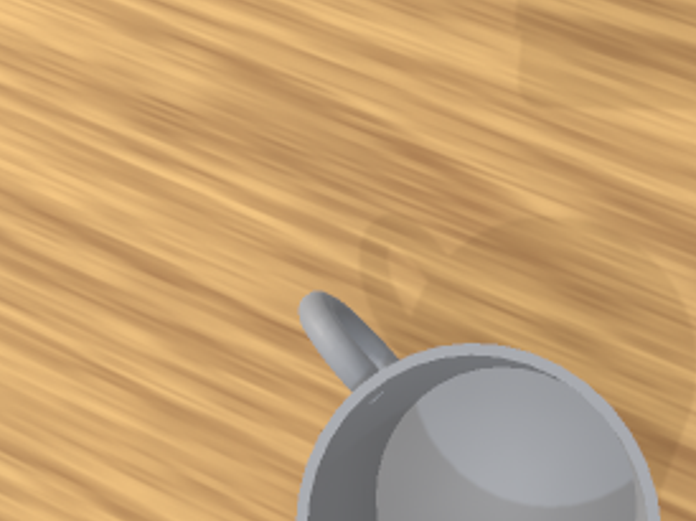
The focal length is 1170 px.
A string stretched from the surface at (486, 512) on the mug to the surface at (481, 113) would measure 0.135 meters.
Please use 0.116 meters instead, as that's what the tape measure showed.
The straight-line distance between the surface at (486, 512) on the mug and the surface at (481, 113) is 0.116 meters.
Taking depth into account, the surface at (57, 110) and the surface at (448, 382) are 0.154 meters apart.
